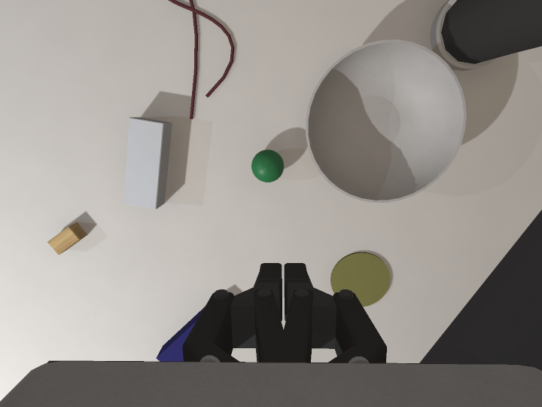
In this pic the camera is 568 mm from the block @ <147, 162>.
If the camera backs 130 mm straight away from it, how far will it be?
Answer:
It works out to 698 mm.
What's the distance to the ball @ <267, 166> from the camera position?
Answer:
It's 553 mm away.
